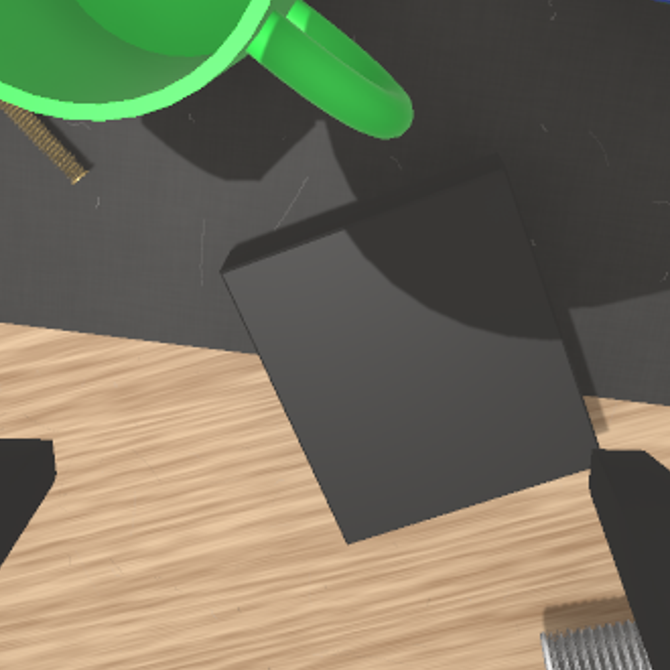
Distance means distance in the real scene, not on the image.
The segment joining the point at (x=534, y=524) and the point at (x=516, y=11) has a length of 16 cm.
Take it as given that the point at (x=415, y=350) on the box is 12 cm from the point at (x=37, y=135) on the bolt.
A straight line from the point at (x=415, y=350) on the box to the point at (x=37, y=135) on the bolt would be 12 cm long.
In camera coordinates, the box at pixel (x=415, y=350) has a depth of 25 cm.
